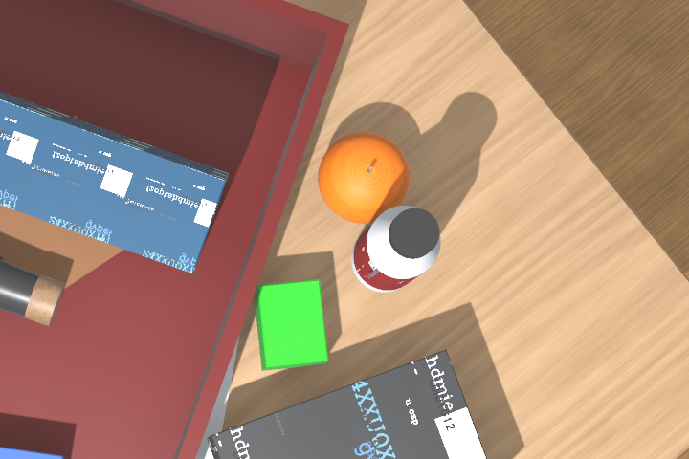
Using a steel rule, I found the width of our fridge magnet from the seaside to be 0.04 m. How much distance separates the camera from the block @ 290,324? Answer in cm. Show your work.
True span ≈ 4.4 cm
Endpoints: (257, 328), (324, 321)
Apparent span = sqrt((324 - 257)^2 + (328 - 321)^2) = 67 px
Focal length ≈ 1980 px
Distance from the camera = focal length * true span / apparent span = 1980 * 4.4 / 67 = 130.0 cm
